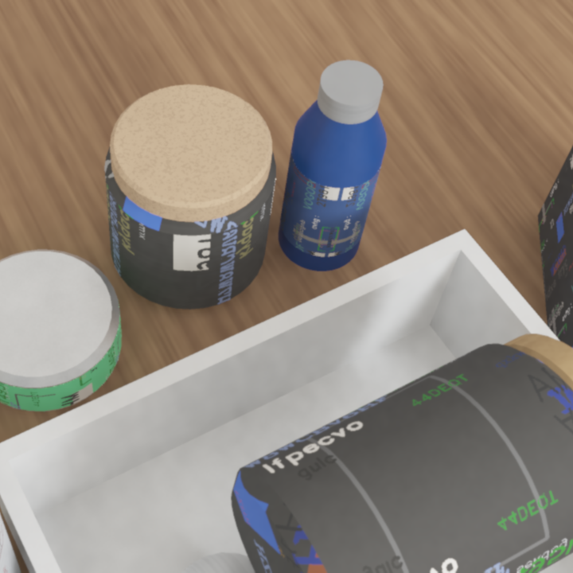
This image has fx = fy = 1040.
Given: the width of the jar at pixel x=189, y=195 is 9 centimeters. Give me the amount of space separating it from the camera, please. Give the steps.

True size = 9.0 cm (your figure)
Edge pixels: (107, 203), (273, 190)
Size in pixels = sqrt((273 - 107)^2 + (203 - 190)^2) = 167 px
Distance = focal length * true size / size in pixels = 1040 * 9.0 / 167 = 56.0 cm
